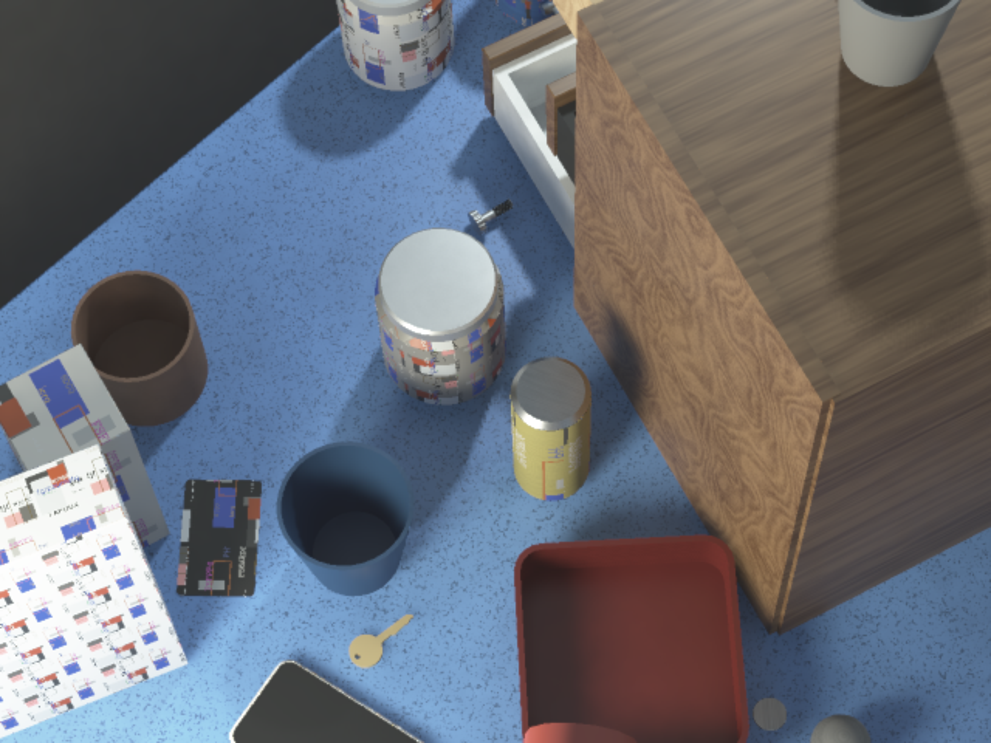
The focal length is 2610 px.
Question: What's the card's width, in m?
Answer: 0.05 metres.

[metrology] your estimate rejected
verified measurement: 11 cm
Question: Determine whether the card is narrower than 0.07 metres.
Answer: No.

